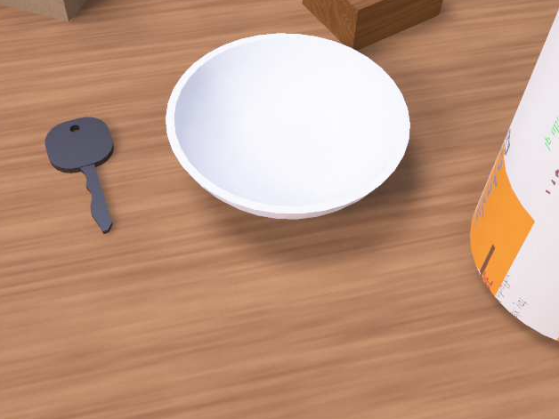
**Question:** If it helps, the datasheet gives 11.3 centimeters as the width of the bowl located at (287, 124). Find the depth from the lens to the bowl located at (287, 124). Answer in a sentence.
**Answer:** It's 37.3 centimeters away.

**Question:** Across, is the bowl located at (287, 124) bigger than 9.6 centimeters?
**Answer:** Yes

